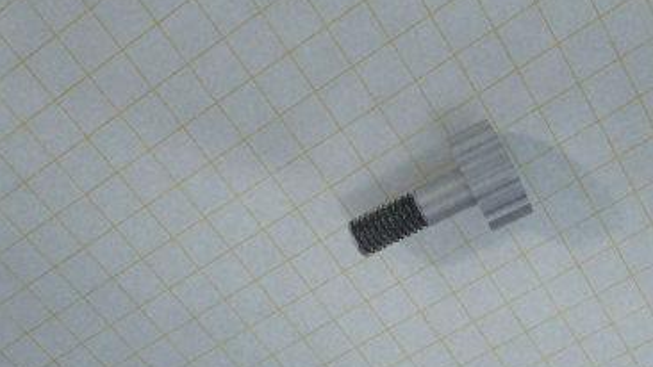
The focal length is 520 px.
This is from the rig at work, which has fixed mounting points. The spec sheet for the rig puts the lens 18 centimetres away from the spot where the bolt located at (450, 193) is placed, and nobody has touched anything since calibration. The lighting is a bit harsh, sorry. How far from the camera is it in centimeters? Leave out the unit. 18
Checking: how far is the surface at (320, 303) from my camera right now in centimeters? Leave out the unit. 23
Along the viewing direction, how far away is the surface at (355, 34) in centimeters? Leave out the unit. 19.4
